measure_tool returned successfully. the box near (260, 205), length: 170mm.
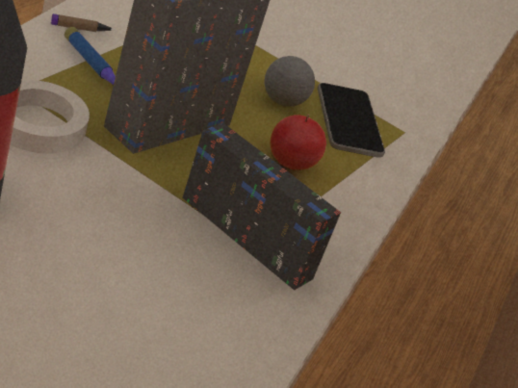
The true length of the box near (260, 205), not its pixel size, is 170mm.
